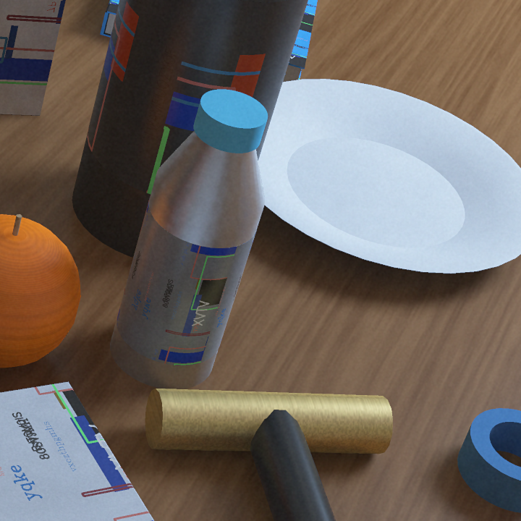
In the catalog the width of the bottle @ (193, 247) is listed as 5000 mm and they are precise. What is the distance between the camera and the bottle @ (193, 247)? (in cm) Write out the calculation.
5000 mm can't be right, so I'll go by the picture.
True size: about 4.9 cm
Edges: (142, 224), (248, 254)
Size in pixels = sqrt((248 - 142)^2 + (254 - 224)^2) = 110 px
Focal length: about 1810 px
Distance from the camera = focal length * true size / size in pixels = 1810 * 4.9 / 110 = 80.6 cm
